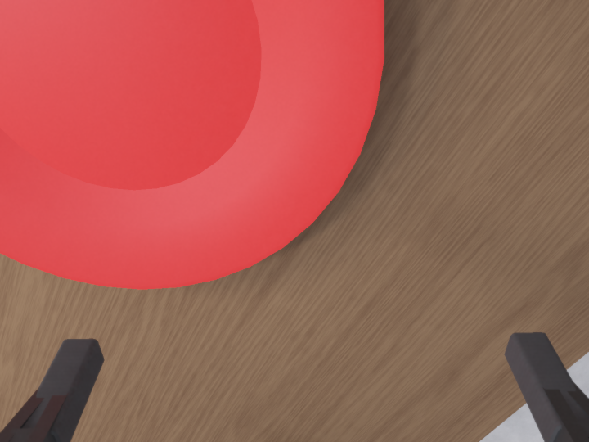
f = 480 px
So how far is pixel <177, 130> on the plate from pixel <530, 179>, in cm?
18.6 centimetres.
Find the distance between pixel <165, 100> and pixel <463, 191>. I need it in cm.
16.1 centimetres.
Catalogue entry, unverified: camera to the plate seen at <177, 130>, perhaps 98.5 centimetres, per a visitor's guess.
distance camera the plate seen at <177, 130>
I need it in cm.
24.4 centimetres.
